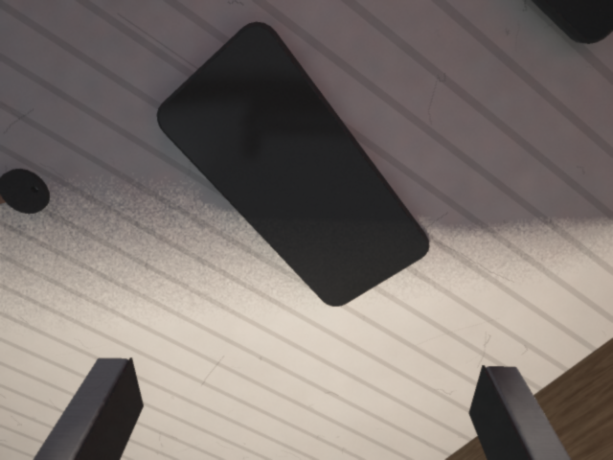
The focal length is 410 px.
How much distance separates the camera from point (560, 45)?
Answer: Around 19.8 centimetres
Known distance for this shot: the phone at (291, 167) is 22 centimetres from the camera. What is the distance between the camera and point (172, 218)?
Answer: Around 24.5 centimetres
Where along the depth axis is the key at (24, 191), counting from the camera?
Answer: Around 23.5 centimetres
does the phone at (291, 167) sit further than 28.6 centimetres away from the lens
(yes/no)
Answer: No
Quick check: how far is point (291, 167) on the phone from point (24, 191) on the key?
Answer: Around 15.6 centimetres
